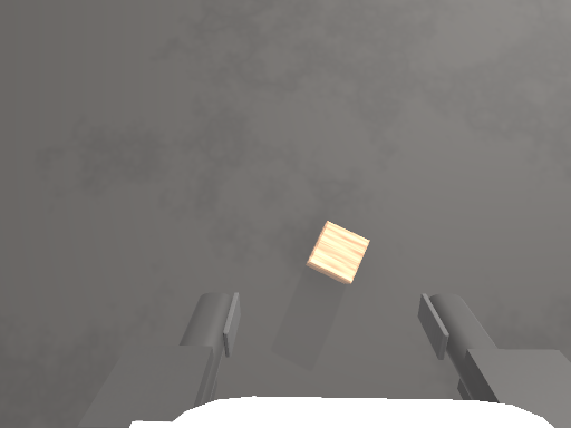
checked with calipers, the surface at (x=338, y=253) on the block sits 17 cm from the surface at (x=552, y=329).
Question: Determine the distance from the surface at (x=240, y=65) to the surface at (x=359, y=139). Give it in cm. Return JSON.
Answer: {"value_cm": 12.1}

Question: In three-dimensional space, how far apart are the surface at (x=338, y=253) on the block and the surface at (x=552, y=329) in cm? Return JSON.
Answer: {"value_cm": 17}

